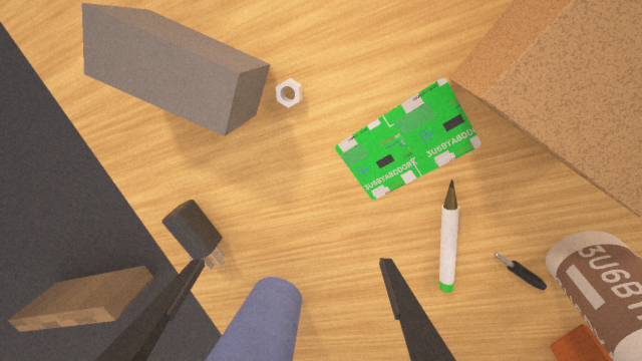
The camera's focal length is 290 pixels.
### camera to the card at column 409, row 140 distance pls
~20 cm

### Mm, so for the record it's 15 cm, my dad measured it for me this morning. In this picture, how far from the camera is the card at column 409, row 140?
15 cm

